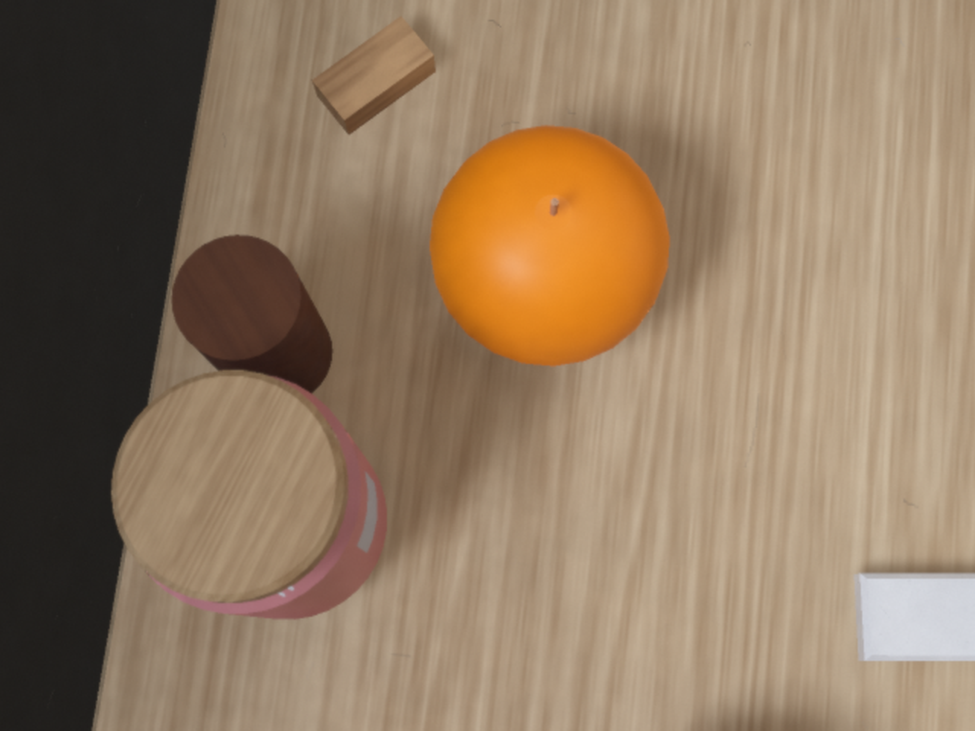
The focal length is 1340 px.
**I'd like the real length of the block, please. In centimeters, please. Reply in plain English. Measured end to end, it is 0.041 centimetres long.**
It looks closer to 4.3 centimetres, so I'd double-check that 0.041 centimetres.

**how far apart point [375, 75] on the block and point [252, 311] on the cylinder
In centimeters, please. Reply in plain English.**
I get 13 centimetres.

